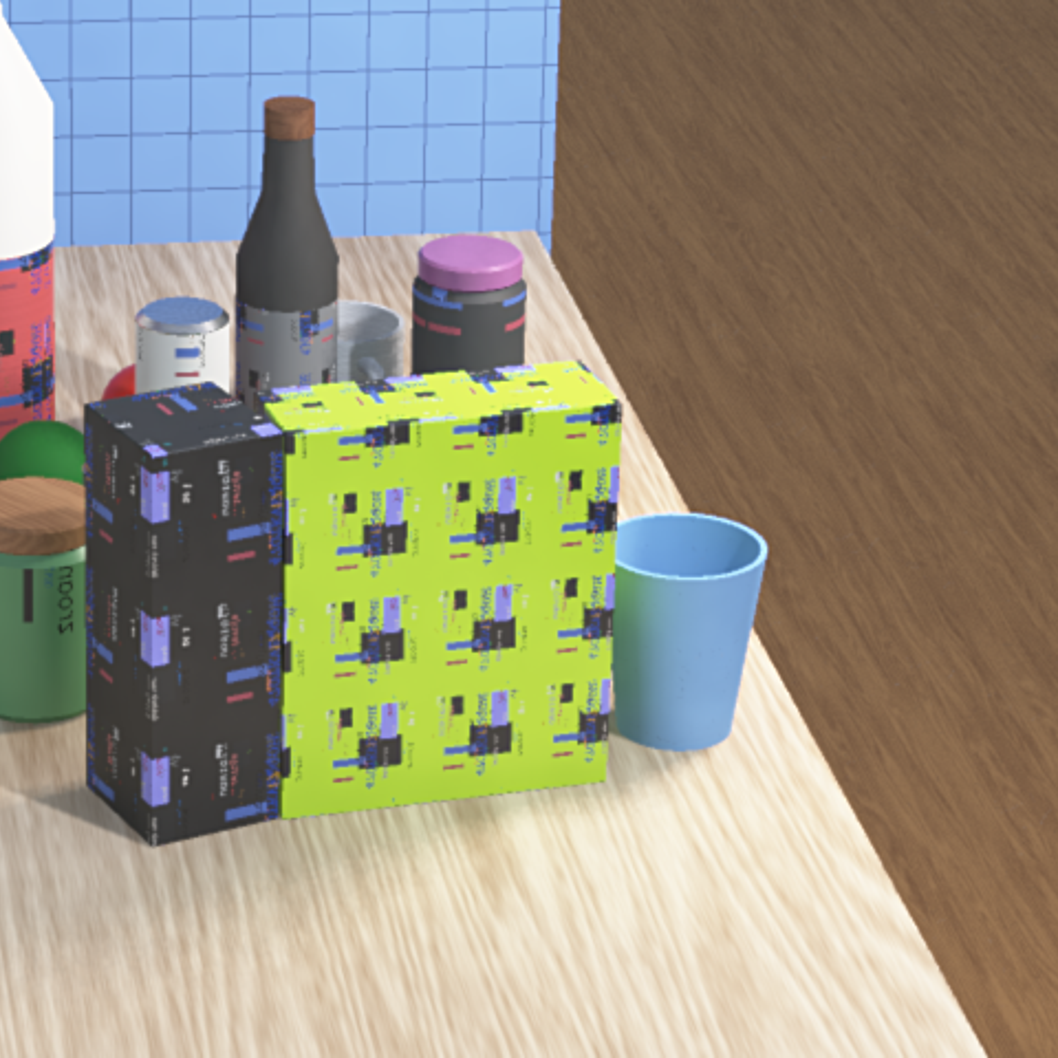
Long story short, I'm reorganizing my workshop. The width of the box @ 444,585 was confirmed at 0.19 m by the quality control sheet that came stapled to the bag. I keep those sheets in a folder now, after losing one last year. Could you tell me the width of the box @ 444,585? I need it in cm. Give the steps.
True span = 19.0 cm (given)
So the width is 19.0 cm.
